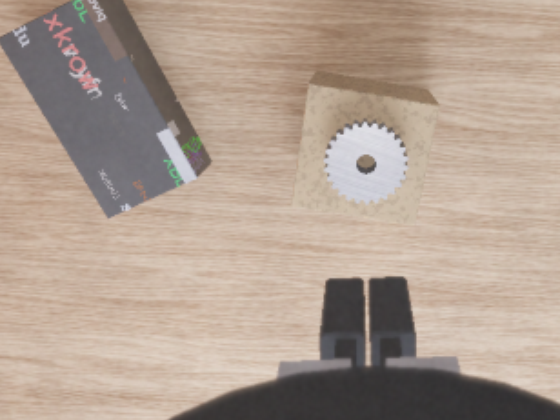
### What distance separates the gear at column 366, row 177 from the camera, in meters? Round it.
about 0.36 metres

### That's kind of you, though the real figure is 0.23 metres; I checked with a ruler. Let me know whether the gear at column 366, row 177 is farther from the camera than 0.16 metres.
yes

